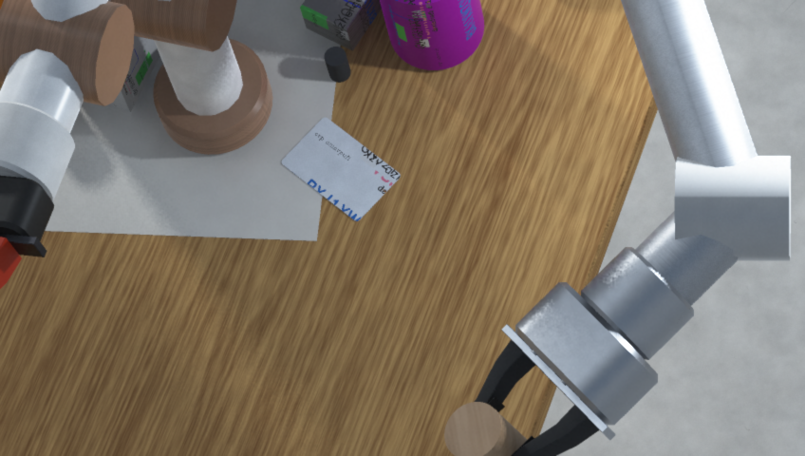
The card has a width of 0.05m.
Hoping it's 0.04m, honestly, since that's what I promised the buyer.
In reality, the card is 0.05m wide.
